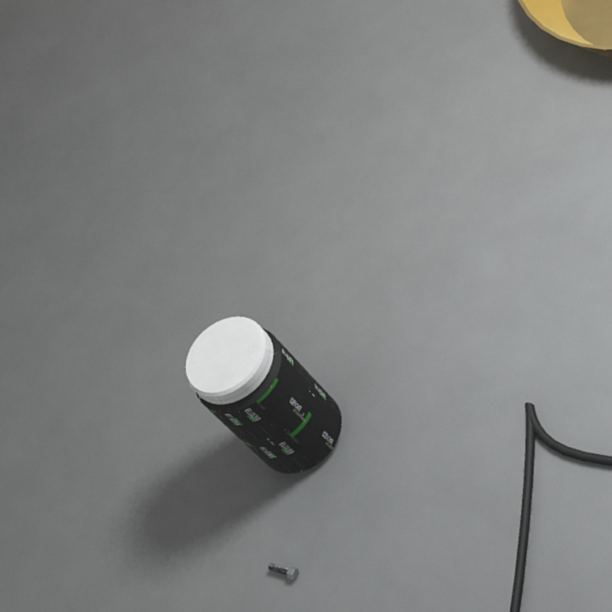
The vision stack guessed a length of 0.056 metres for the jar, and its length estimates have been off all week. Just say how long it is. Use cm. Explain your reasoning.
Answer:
Distance ~ 118.7 cm
Edge pixels: (202, 333), (325, 456)
Size in the image = sqrt((325 - 202)**2 + (456 - 333)**2) = 174 px
Focal length ~ 1680 px
Physical size = distance * size in the image / focal length = 118.7 * 174 / 1680 = 12.3 cm
